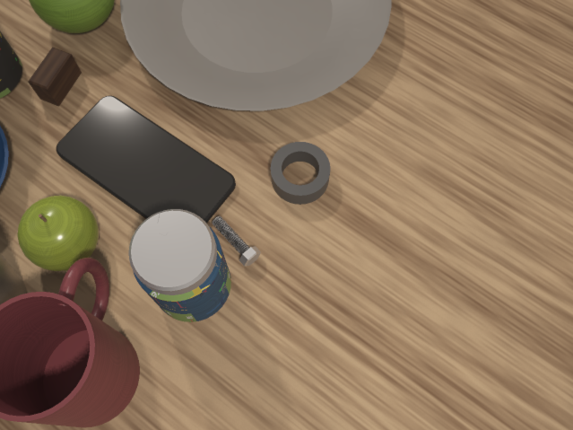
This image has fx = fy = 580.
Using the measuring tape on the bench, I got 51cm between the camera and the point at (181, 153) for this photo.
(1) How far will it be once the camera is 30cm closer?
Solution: 21cm.
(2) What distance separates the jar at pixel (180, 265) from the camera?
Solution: Approx. 38cm.
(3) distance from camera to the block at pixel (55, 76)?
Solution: Approx. 51.5cm.
